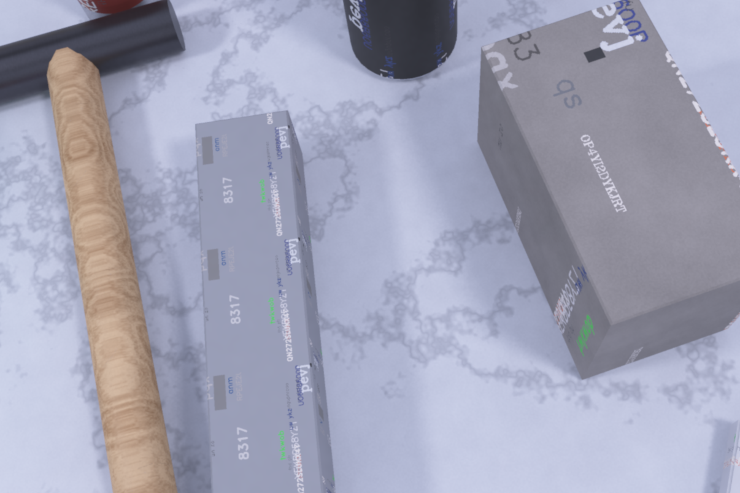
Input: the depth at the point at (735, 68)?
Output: About 42.4 cm.
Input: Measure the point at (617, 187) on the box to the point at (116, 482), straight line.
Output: About 22.3 cm.
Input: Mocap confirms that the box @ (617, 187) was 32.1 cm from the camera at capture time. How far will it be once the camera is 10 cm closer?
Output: 22.1 cm.
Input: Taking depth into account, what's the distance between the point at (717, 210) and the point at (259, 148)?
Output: About 18.5 cm.
